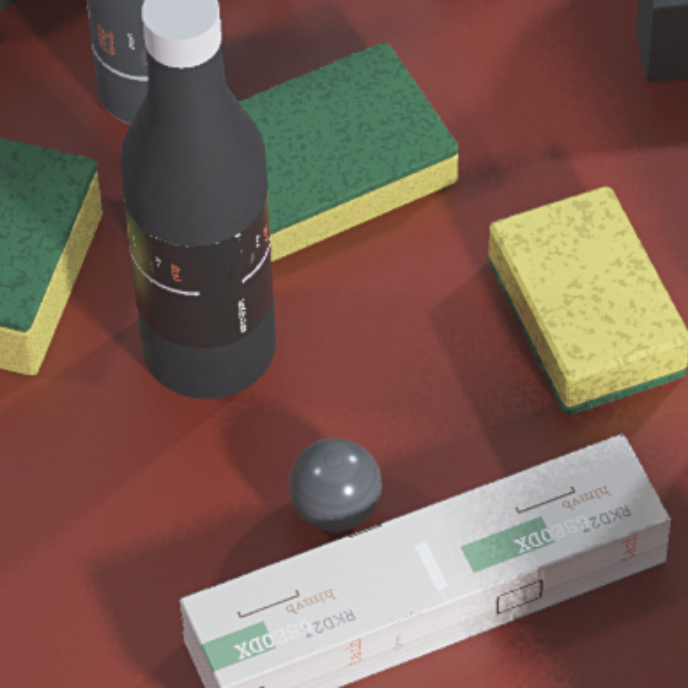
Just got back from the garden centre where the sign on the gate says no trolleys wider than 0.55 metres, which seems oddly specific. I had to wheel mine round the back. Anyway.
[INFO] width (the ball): 0.04 metres
